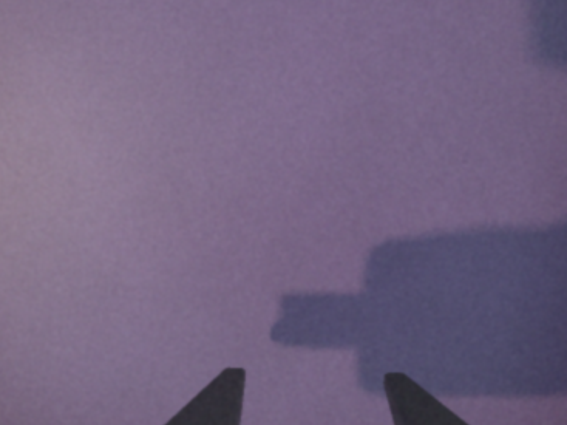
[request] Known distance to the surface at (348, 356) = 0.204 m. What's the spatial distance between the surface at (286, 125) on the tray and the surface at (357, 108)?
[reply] around 0.025 m
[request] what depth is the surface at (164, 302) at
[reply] around 0.197 m
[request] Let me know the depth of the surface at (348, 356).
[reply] 0.204 m
